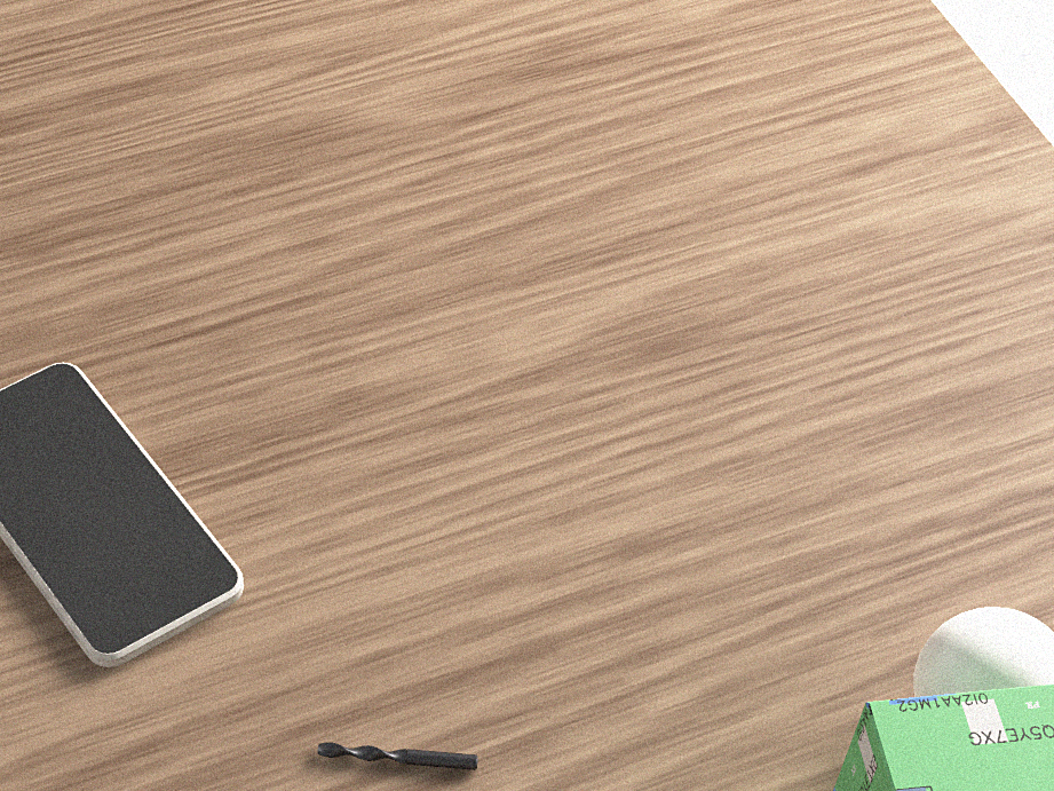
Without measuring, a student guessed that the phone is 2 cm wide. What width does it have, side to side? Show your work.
Distance from the camera ~ 88.6 cm
Edges: (19, 560), (154, 462)
Size in the image = sqrt((154 - 19)**2 + (560 - 462)**2) = 167 px
Focal length ~ 2220 px
Real size = distance from the camera * size in the image / focal length = 88.6 * 167 / 2220 = 6.7 cm
